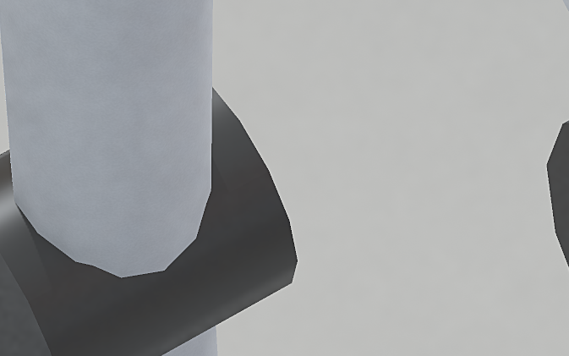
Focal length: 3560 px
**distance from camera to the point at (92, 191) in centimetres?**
101.9 cm

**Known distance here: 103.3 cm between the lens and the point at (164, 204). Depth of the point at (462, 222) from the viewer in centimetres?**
227.6 cm

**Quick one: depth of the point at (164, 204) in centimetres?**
103.3 cm

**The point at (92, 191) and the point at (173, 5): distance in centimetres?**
8.8 cm

